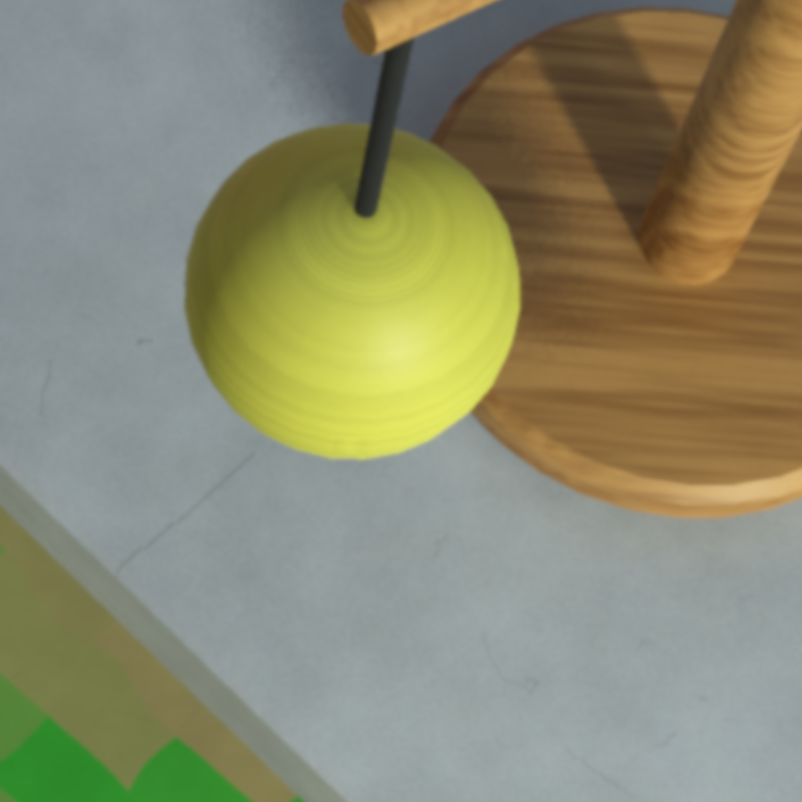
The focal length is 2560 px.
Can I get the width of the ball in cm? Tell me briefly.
Something like 5.5 cm.
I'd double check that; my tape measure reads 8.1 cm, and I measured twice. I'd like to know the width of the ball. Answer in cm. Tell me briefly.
8.1 cm
